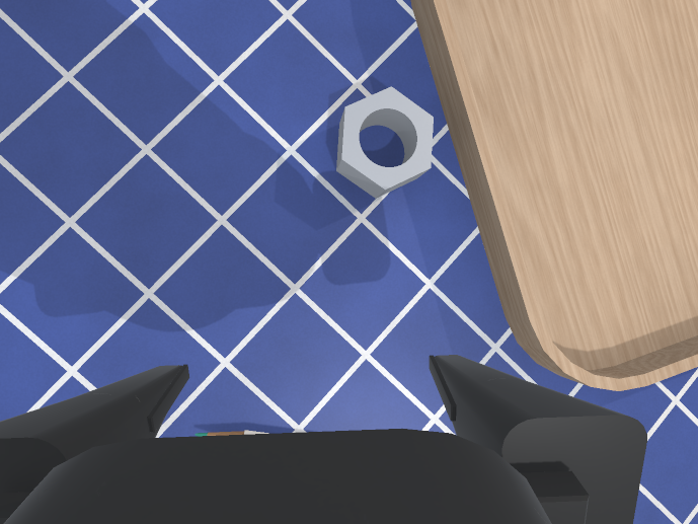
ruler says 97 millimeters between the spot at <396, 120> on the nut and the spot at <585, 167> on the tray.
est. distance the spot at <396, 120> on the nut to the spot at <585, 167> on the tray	97 millimeters
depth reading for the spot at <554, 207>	209 millimeters
